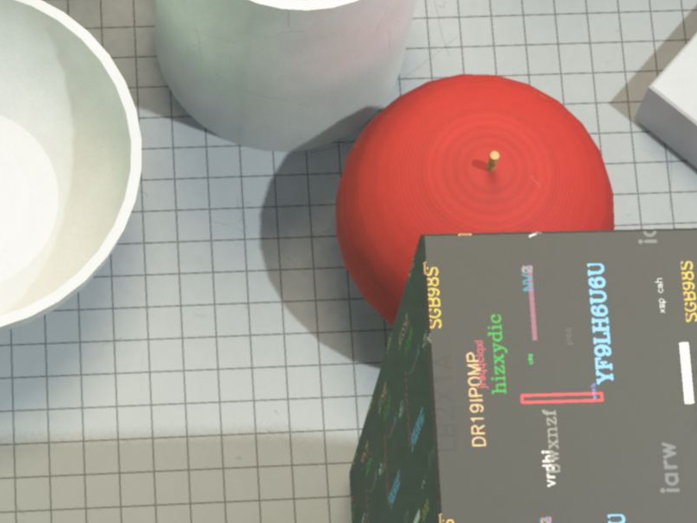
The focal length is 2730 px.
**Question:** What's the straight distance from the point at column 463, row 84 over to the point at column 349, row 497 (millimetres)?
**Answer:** Approx. 130 millimetres.

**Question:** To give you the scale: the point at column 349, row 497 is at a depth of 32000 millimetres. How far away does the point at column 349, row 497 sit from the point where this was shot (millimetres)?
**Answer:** Roughly 826 millimetres. The 32000 millimetres figure must have the wrong number or unit.

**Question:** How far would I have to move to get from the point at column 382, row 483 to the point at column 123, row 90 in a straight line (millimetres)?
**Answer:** Approx. 163 millimetres.

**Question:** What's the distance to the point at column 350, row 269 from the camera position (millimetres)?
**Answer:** Approx. 810 millimetres.

